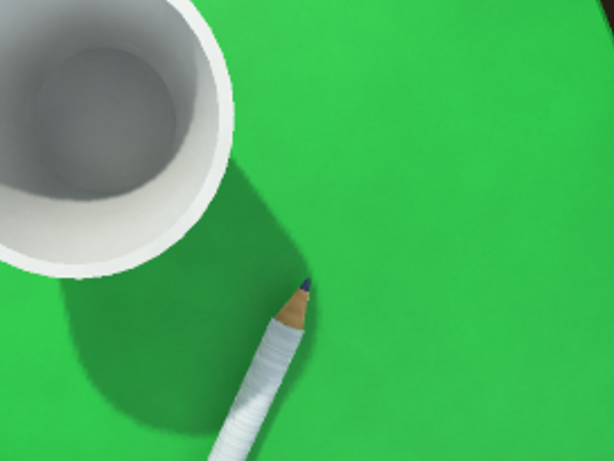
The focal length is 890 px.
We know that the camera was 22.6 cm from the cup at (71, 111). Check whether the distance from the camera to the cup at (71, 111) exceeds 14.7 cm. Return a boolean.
true
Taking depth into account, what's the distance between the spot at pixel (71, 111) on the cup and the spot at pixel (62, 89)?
0.6 cm
